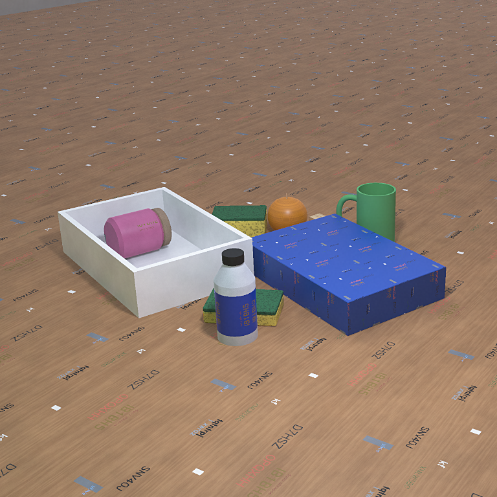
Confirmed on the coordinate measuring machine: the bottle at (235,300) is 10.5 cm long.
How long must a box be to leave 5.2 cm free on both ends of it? That would be 20.9 cm.
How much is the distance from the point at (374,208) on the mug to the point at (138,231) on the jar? Straight line: 30.3 cm.
